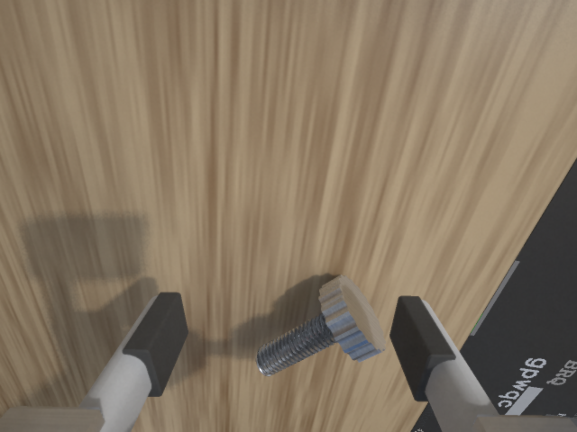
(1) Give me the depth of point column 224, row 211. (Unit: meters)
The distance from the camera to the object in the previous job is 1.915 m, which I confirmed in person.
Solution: Somewhere near 0.133 m.
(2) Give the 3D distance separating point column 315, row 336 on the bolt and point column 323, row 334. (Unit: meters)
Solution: That's roughly 0.004 m.
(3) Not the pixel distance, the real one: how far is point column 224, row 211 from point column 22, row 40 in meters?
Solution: Estimated: 0.101 m.
